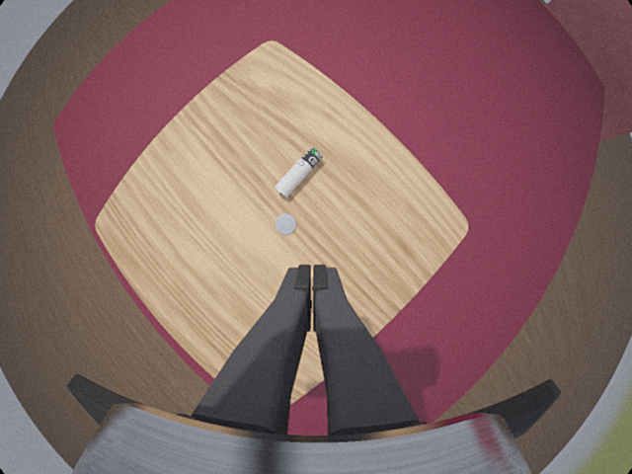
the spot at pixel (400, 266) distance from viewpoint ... 22.2 cm
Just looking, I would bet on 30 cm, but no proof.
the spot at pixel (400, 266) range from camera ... 22.2 cm
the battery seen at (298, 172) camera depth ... 20.5 cm
